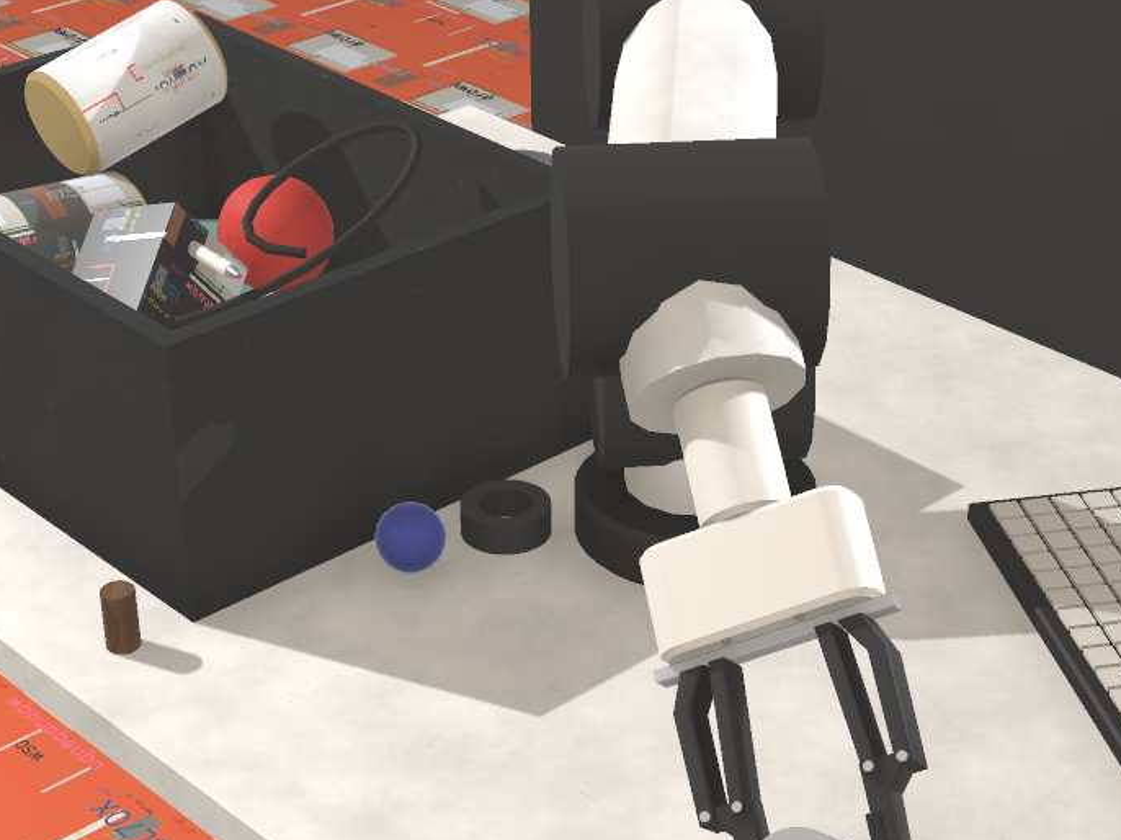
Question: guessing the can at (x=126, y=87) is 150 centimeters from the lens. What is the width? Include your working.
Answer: Depth ≈ 157.8 cm
Endpoints: (96, 36), (157, 138)
Apparent size = √((157 - 96)² + (138 - 36)²) = 119 px
Focal length ≈ 2500 px
Real size = depth × apparent size / focal length = 157.8 × 119 / 2500 = 7.5 cm
